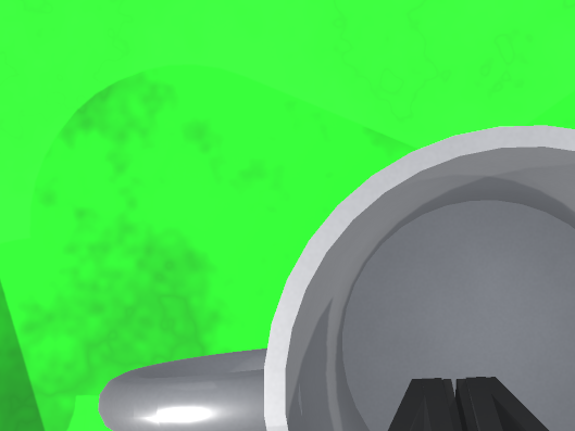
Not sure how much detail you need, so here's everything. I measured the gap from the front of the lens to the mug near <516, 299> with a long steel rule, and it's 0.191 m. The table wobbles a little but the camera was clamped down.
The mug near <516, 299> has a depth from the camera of 0.191 m.
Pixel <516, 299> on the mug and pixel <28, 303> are 0.12 m apart.
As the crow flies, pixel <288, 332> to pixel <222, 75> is 0.107 m.
